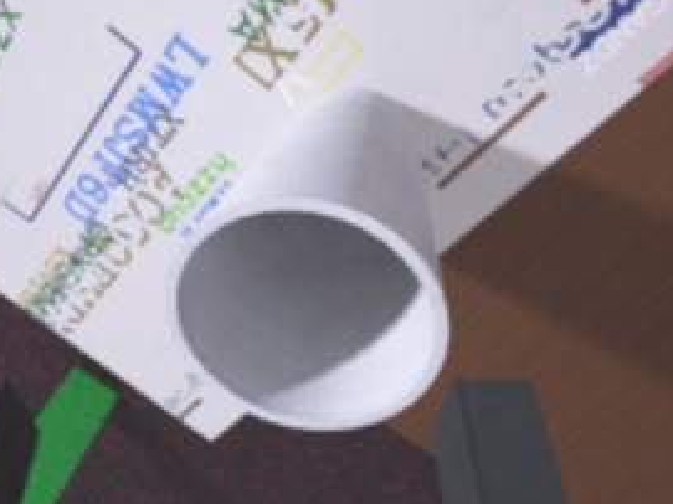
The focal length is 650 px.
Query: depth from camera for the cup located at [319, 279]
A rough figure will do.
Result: 0.21 m
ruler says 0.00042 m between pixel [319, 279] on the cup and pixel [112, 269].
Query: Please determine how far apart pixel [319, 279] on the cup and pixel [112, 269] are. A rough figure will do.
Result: That 0.00042 m doesn't fit this picture. I'd estimate 0.12 m.
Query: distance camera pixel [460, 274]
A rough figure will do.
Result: 0.27 m
